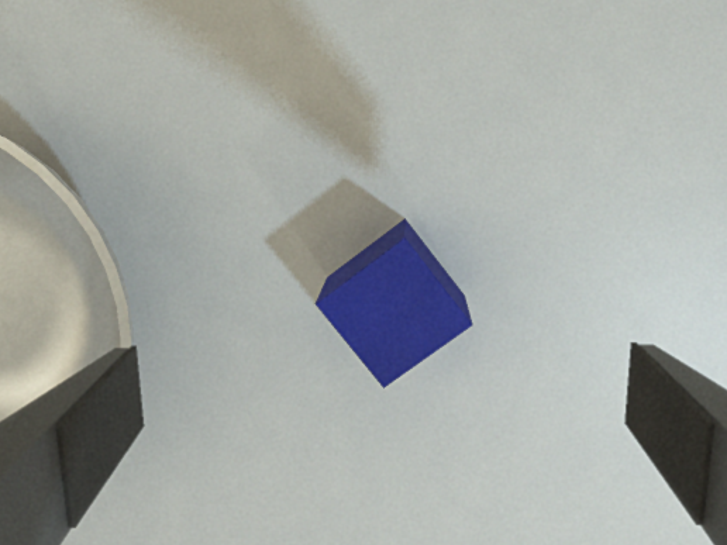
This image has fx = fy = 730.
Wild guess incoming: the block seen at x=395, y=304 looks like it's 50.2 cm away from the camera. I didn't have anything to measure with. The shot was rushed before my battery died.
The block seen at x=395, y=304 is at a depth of 20.3 cm.
